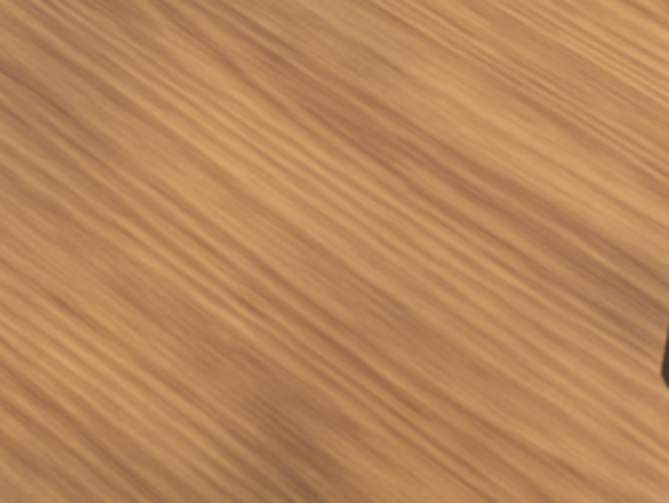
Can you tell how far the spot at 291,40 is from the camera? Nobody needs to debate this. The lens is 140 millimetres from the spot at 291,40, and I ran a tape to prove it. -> 140 millimetres, going by the figure you gave.
